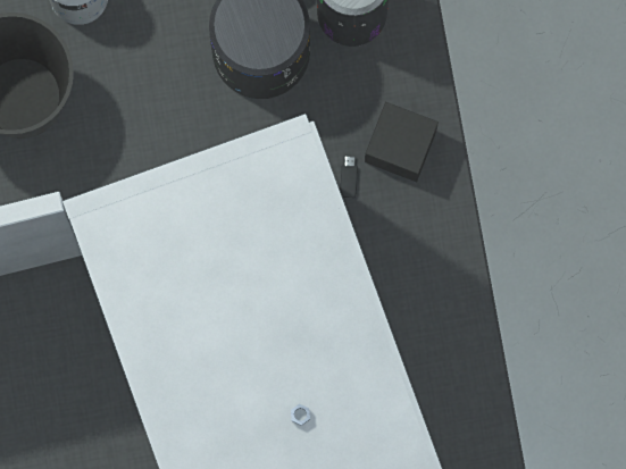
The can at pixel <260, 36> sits 2.98 meters from the camera.
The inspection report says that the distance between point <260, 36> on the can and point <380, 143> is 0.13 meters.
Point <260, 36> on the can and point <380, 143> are 0.13 meters apart.
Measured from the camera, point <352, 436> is 2.8 meters away.
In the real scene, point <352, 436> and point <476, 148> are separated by 1.21 meters, point to point.
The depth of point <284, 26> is 2.97 meters.
